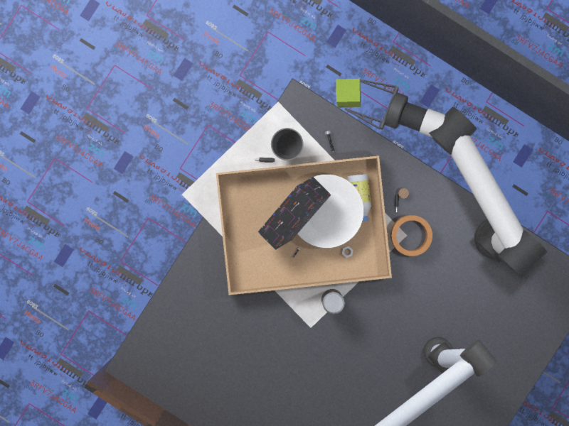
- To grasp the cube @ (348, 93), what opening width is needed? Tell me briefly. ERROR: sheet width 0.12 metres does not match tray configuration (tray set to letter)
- 0.06 metres, roughly.
